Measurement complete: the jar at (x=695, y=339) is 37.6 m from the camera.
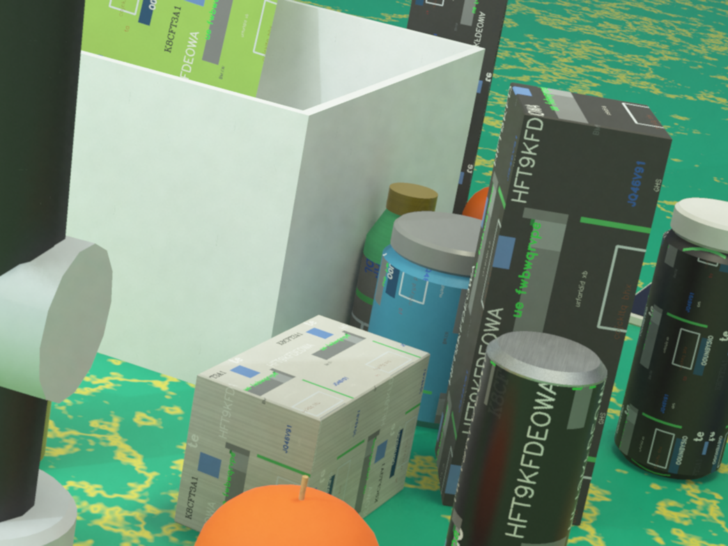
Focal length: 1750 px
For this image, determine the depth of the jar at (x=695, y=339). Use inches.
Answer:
Roughly 37.6 in. The 37.6 m figure must have the wrong number or unit.
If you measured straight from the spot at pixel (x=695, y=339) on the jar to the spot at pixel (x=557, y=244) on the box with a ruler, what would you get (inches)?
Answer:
~5.5 in
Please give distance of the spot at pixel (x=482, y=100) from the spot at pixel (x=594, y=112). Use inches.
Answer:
~16.9 in
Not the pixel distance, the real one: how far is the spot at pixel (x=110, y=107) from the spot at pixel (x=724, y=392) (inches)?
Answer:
~14.8 in
